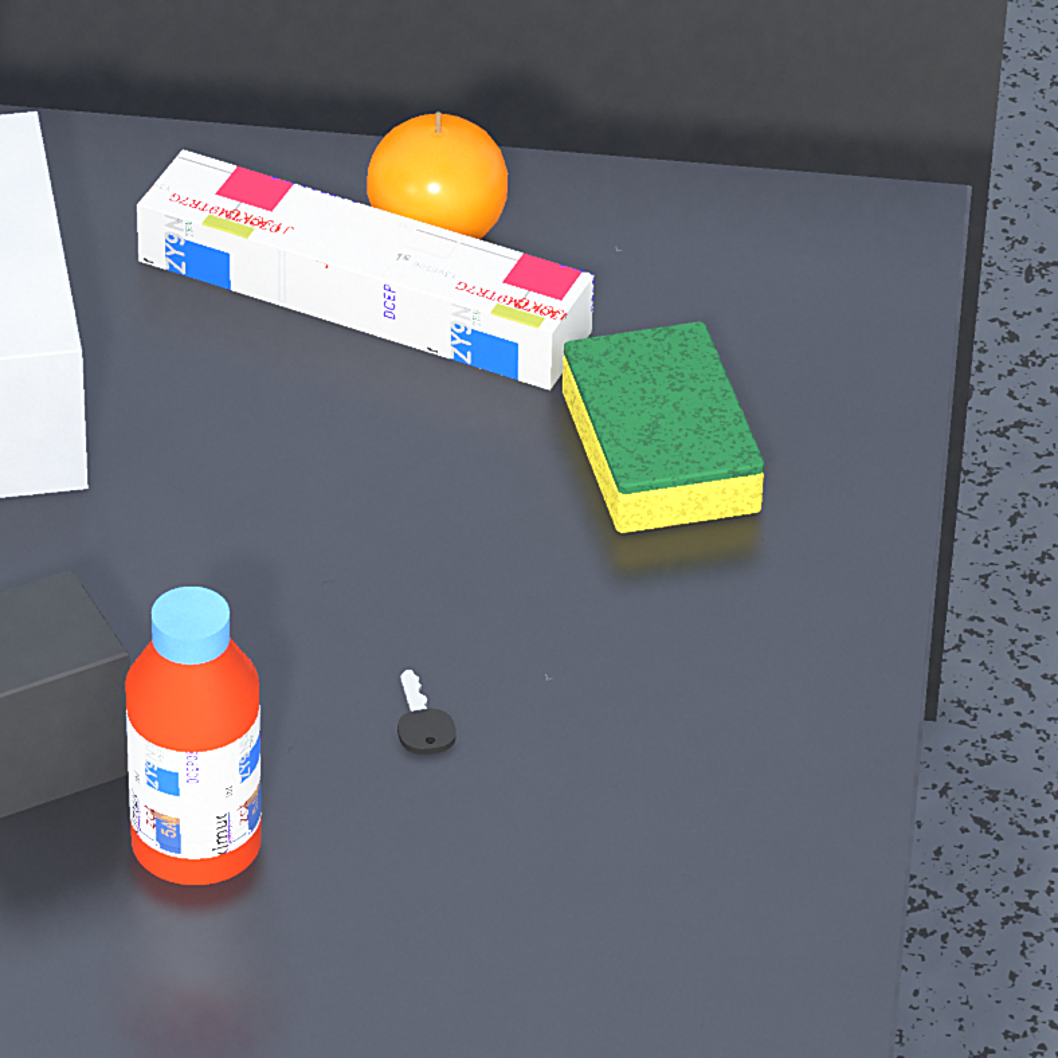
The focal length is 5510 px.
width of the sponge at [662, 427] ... 0.07 meters
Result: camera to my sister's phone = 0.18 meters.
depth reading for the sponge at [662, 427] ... 2.33 meters
